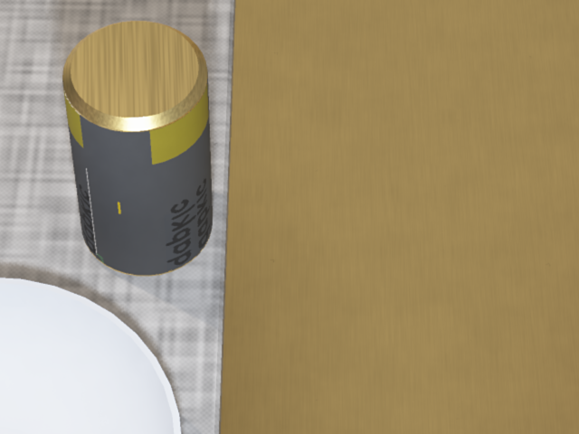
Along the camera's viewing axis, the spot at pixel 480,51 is 82 inches out.
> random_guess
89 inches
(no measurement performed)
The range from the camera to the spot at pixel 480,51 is 82 inches.
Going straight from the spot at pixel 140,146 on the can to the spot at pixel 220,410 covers 5.6 inches.
